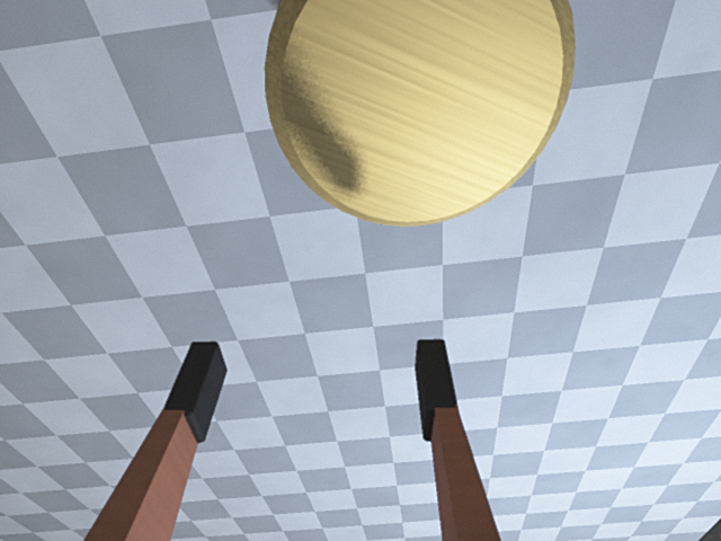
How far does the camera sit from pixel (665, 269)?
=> Approx. 278 millimeters.
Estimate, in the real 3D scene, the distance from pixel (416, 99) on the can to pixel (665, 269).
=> Approx. 270 millimeters.
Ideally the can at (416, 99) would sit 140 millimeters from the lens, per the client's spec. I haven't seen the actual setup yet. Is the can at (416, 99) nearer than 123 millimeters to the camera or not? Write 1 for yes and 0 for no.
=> 1
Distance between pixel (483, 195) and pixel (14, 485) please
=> Approx. 573 millimeters.
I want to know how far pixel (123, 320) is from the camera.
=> Approx. 297 millimeters.
